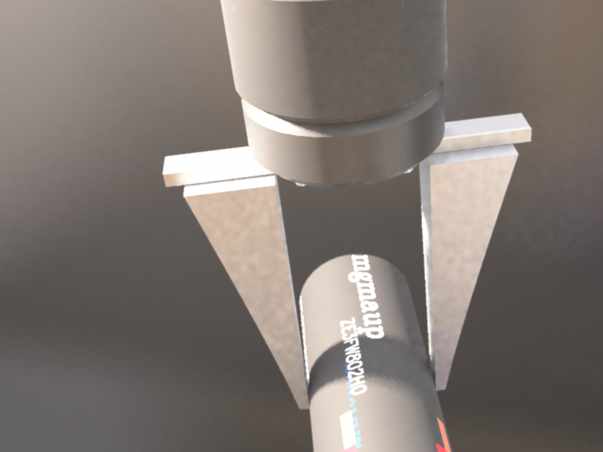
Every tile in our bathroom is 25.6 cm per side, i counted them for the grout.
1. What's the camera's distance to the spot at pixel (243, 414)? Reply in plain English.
68.5 cm from the camera.
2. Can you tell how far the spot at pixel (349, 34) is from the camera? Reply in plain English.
Close to 24.4 cm.
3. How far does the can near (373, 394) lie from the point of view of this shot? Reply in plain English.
That's 33.2 cm.
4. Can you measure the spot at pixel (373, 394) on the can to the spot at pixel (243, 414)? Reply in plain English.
approx 36.9 cm
